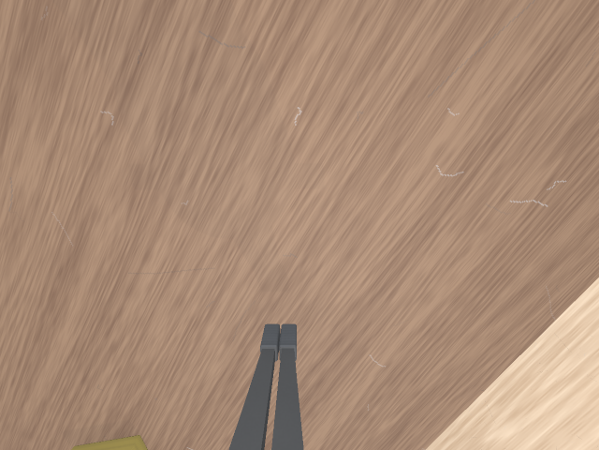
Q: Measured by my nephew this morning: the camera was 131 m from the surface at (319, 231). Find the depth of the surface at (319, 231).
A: It looks closer to 131 mm, so I'd double-check that 131 m.
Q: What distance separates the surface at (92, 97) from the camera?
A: 114 mm
